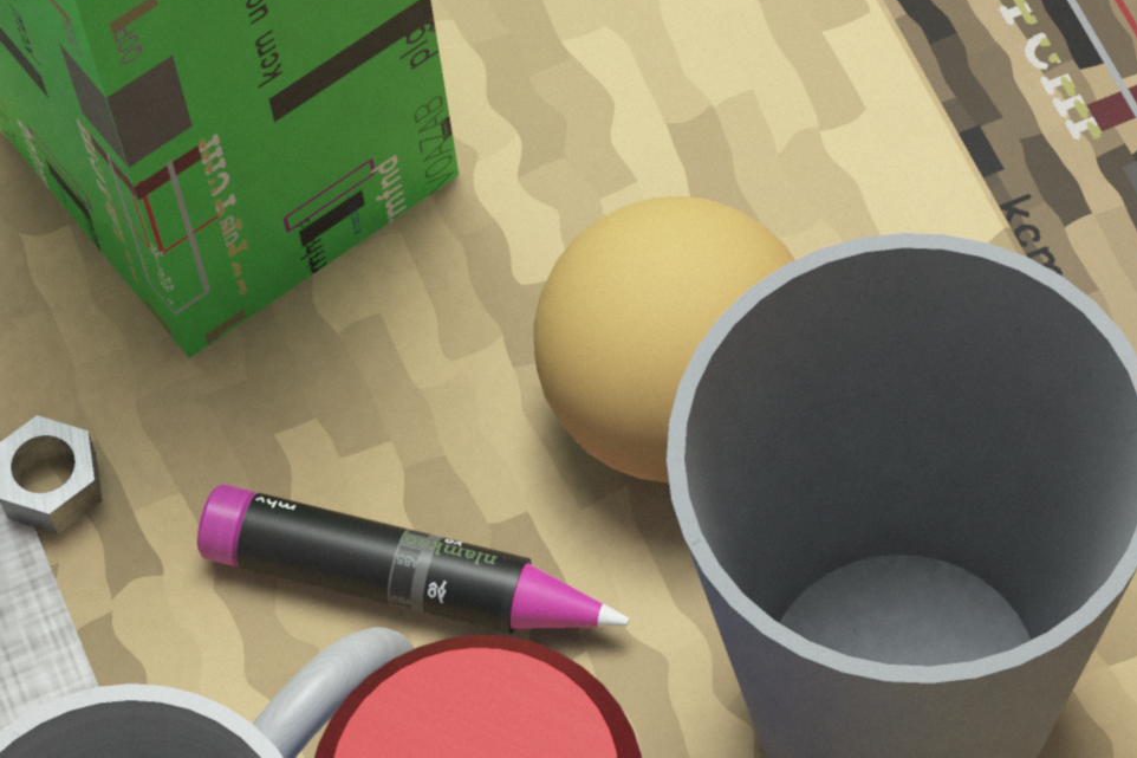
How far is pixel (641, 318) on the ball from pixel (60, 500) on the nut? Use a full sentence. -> The direct distance between pixel (641, 318) on the ball and pixel (60, 500) on the nut works out to 12.5 cm.
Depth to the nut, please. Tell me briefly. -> The nut is at a depth of 72.8 cm.
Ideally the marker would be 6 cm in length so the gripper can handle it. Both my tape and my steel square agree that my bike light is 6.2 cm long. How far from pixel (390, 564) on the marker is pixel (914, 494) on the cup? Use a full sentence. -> Measured point to point, pixel (914, 494) on the cup and pixel (390, 564) on the marker are 10.3 cm apart.
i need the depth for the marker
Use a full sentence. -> The marker has a depth from the camera of 71.9 cm.
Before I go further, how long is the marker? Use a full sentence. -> The true length of the marker, not its pixel size, is 8.7 cm.
